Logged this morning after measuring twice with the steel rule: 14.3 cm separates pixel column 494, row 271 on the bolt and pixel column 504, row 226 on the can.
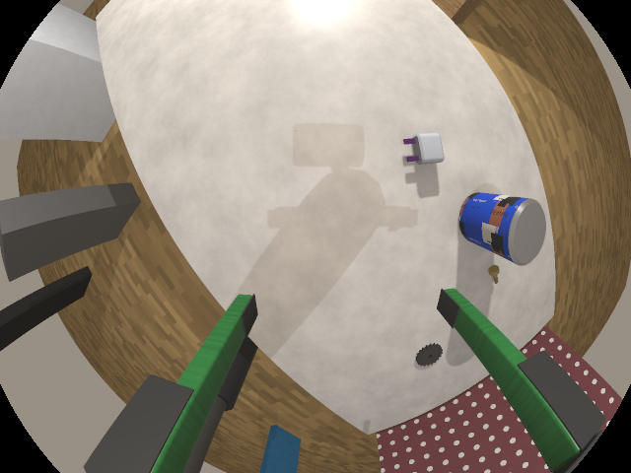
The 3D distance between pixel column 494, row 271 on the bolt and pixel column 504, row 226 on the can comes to 14.3 cm.
